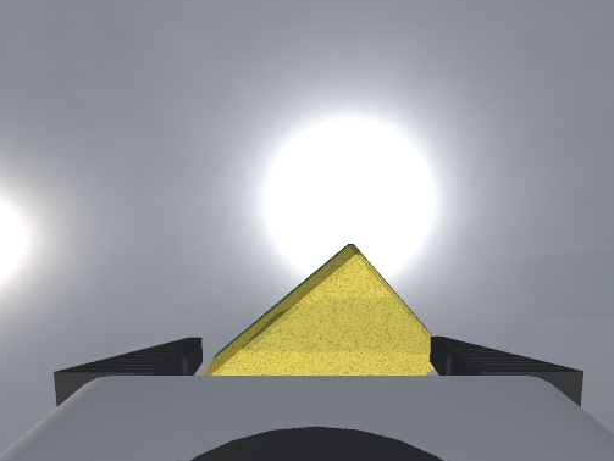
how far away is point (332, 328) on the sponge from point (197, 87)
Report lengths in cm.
About 14.5 cm.
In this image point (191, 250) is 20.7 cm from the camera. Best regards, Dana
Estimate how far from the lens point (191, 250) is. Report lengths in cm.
The answer is 20.7 cm.
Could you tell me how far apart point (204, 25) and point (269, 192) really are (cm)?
Straight line: 9.3 cm.
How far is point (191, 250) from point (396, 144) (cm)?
12.9 cm
